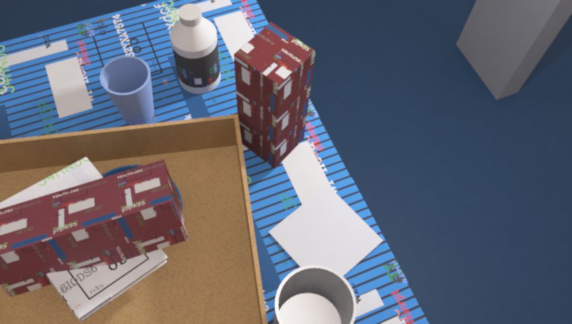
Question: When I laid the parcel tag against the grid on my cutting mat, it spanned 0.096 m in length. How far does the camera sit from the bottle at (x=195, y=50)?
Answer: Around 0.758 m

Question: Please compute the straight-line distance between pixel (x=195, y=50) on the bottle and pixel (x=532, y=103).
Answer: Around 1.628 m

